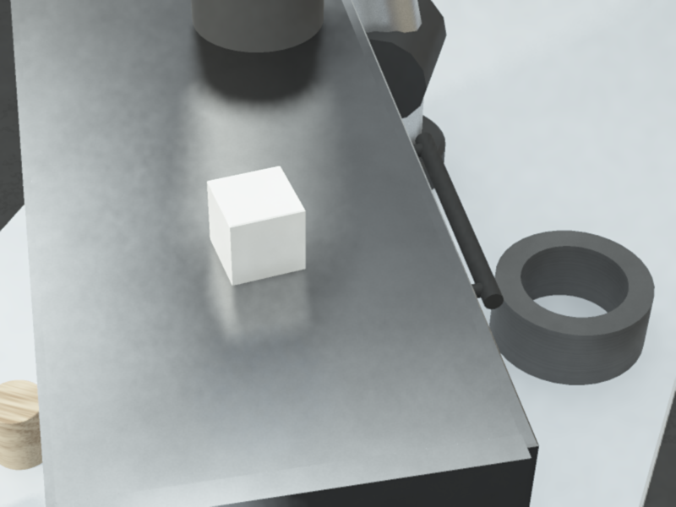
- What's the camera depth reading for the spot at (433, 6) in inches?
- Around 44 inches.
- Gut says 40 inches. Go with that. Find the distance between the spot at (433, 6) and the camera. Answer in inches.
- Around 44 inches.
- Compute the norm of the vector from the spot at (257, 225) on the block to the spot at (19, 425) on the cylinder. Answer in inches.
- Around 13 inches.
